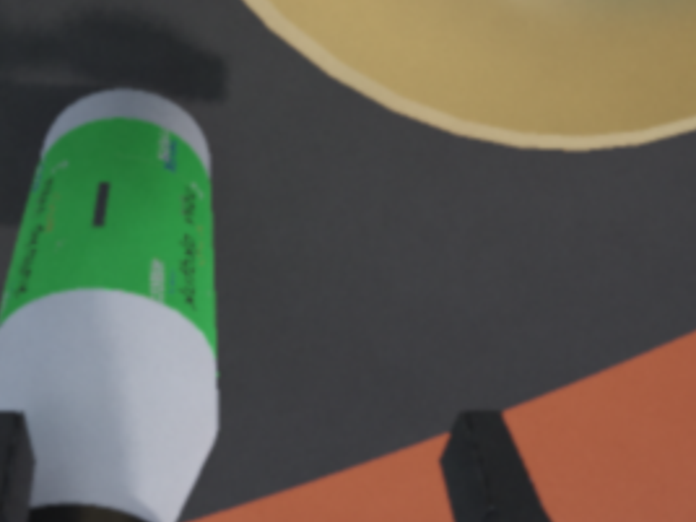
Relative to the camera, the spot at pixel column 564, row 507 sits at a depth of 63.5 inches.
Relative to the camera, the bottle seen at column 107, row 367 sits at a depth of 4.7 inches.
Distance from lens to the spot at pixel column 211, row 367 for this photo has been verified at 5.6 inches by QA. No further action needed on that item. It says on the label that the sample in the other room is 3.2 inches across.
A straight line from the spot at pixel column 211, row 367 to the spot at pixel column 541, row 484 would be 60.1 inches long.
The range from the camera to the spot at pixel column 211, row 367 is 5.6 inches.
